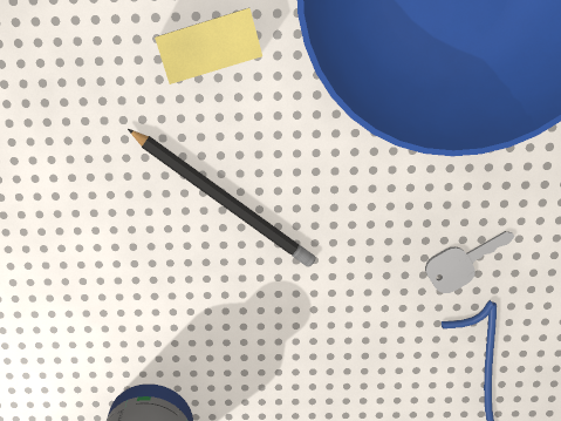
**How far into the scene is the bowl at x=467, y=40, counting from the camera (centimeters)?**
37.4

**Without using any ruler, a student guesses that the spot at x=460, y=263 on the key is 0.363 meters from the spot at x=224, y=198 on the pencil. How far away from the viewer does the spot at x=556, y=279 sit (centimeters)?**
42.3

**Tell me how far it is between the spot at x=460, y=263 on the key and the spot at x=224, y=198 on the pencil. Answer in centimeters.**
14.7

